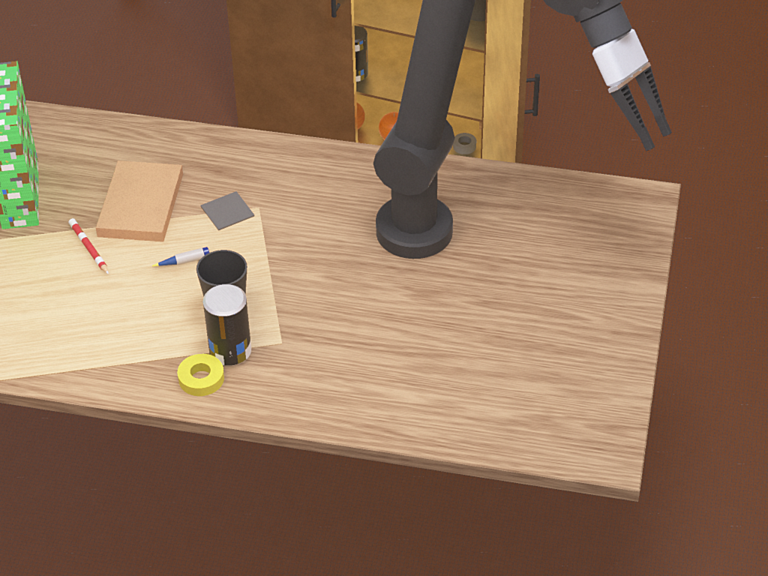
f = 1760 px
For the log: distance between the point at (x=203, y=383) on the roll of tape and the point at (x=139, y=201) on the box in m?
0.42 meters
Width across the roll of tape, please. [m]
0.07 meters
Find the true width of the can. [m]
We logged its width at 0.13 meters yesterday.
0.13 meters
